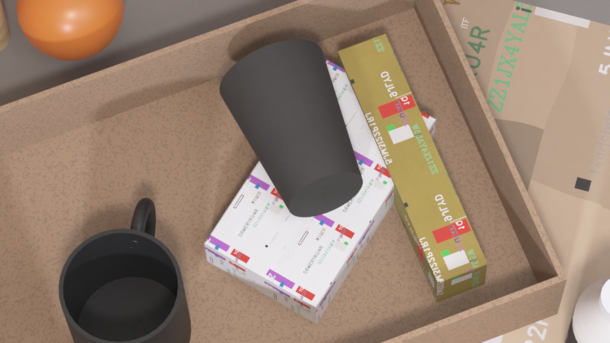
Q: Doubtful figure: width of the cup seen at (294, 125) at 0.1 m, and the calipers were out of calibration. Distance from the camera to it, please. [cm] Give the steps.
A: Actual size ≈ 6.7 cm
Edge pixels: (249, 144), (341, 114)
Size in the image = √((341 - 249)² + (144 - 114)²) = 97 px
Focal length ≈ 2330 px
Distance from the camera = focal length × actual size / size in the image = 2330 × 6.7 / 97 = 160.9 cm
